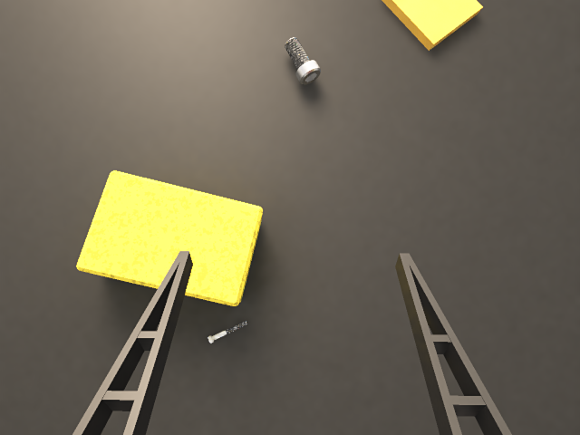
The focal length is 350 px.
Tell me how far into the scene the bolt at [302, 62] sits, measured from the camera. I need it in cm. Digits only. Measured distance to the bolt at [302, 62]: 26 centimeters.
26
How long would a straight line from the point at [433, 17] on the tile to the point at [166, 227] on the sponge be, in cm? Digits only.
26.8
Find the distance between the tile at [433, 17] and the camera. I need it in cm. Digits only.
28.7
